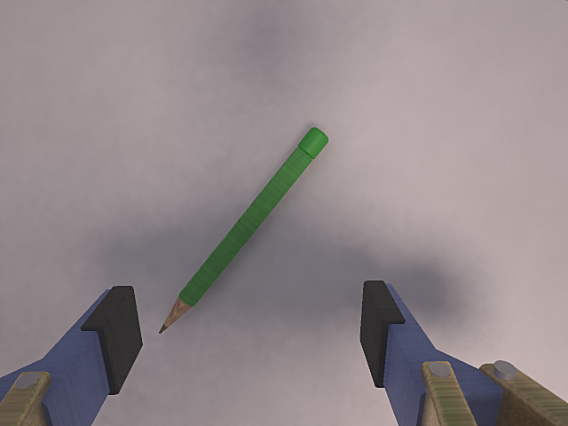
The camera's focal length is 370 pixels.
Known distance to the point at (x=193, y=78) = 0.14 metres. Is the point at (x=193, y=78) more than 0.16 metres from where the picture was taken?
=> No
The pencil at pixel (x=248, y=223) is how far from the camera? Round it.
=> About 0.12 metres
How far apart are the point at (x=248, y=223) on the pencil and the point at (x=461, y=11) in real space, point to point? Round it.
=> About 0.09 metres
